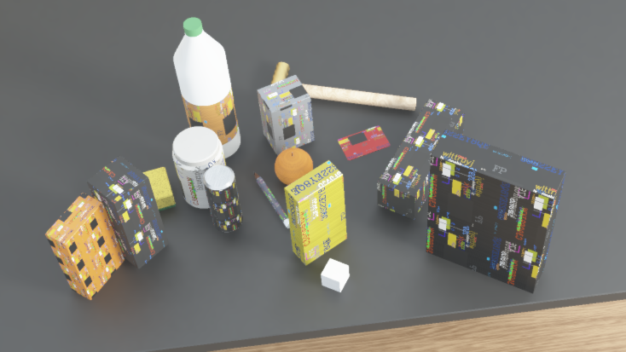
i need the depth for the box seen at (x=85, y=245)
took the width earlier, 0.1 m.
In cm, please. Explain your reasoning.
Actual span = 10.0 cm (from the question)
Edge pixels: (58, 259), (113, 233)
Apparent span = sqrt((113 - 58)^2 + (259 - 233)^2) = 61 px
Focal length ≈ 1020 px
Depth = focal length * actual span / apparent span = 1020 * 10.0 / 61 = 167.2 cm
